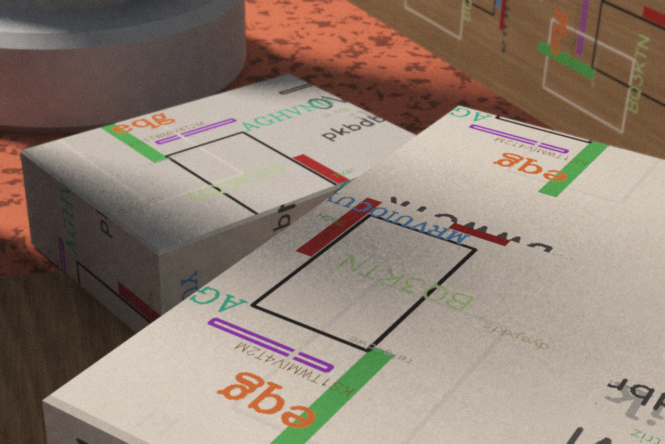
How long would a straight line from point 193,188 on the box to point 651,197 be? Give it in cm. approx. 11.9 centimetres
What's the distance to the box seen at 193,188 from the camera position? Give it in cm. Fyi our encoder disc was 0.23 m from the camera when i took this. approx. 27.7 centimetres
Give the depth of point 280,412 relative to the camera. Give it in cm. approx. 14.6 centimetres
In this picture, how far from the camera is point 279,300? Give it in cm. approx. 16.9 centimetres
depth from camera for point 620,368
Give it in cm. approx. 15.6 centimetres
